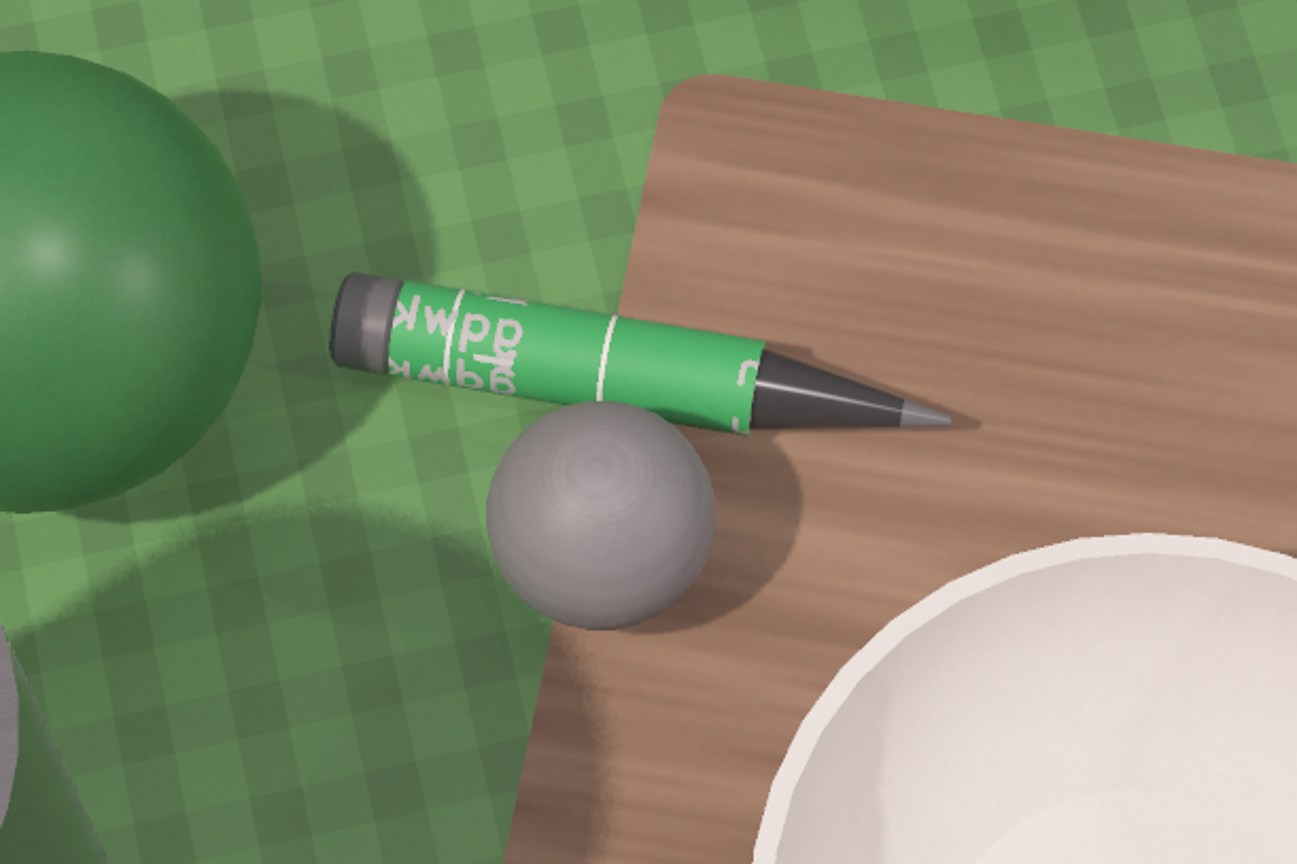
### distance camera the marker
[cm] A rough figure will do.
57 cm

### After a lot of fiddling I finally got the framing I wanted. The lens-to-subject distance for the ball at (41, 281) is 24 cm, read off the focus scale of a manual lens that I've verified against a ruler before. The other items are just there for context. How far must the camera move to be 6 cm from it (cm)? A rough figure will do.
18 cm

